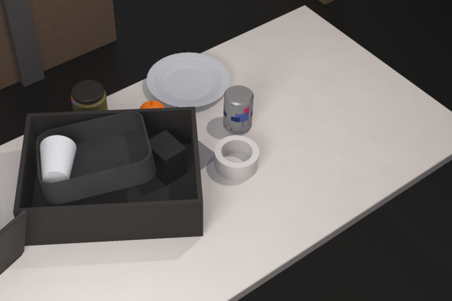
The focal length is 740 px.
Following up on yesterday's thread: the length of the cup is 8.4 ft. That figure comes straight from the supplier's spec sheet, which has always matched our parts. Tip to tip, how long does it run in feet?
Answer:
It looks closer to 0.3 ft, so I'd double-check that 8.4 ft.
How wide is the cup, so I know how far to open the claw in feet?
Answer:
0.2 ft
